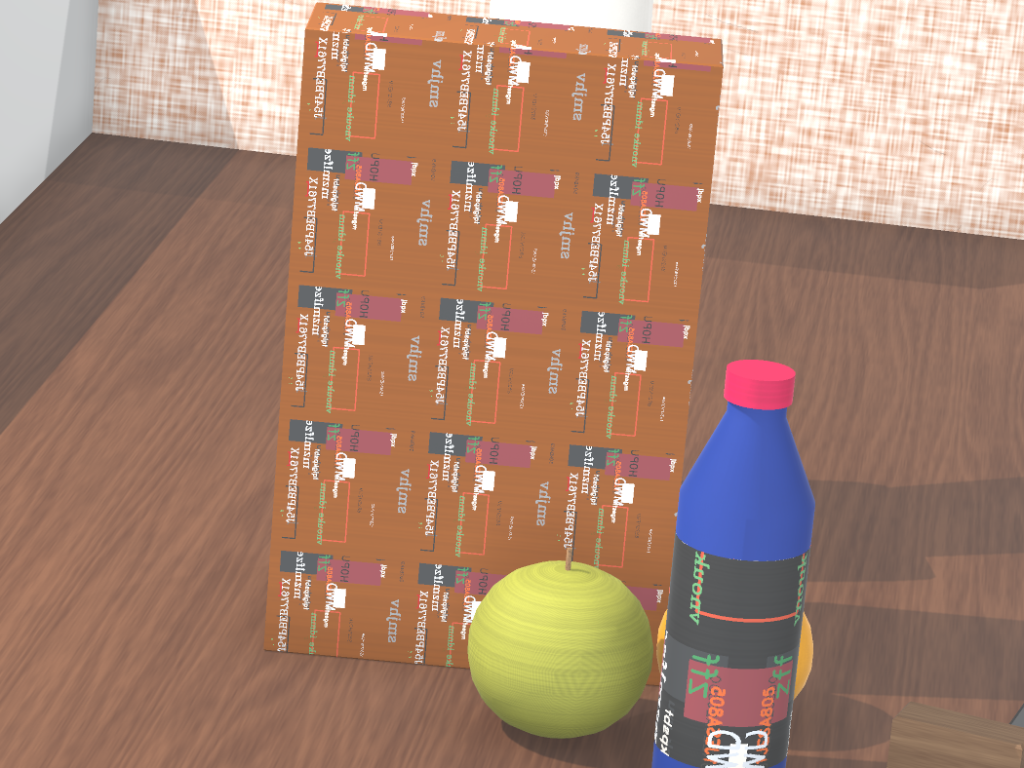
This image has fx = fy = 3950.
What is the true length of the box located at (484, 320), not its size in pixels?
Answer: ~0.31 metres
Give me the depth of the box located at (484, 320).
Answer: ~1.81 metres
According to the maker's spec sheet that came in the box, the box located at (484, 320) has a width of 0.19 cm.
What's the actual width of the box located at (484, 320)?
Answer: It looks closer to 0.19 metres, so I'd double-check that 0.19 cm.
